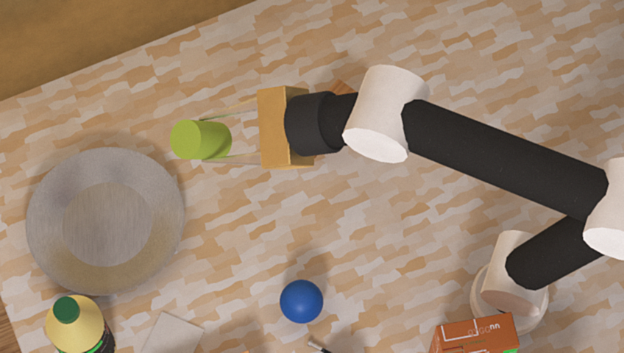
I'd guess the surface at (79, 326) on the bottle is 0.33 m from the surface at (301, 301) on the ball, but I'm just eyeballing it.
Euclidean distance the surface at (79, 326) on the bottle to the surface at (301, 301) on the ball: 0.29 m
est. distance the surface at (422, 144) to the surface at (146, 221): 0.5 m
